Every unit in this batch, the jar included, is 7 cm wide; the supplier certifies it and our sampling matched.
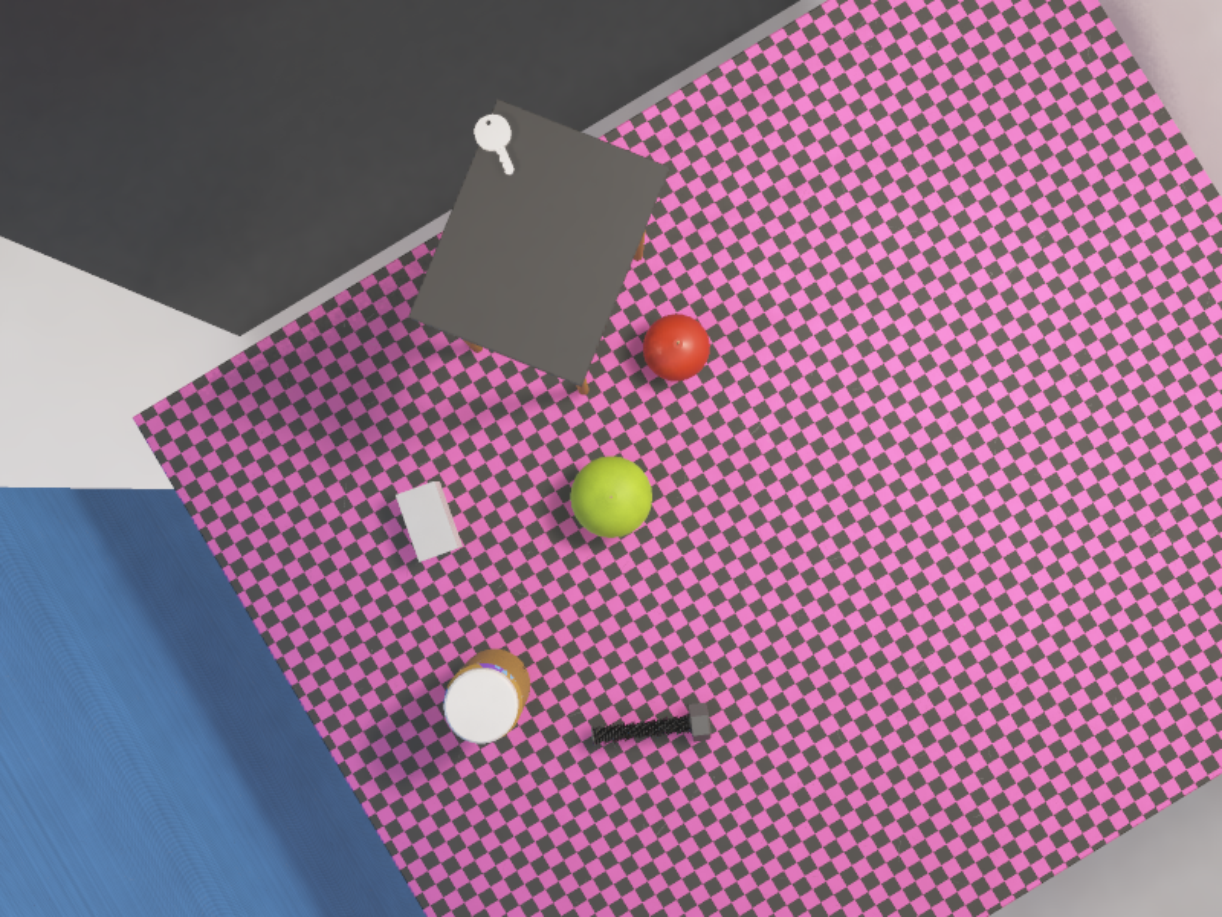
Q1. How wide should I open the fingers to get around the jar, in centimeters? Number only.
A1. 7

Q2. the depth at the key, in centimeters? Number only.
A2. 91

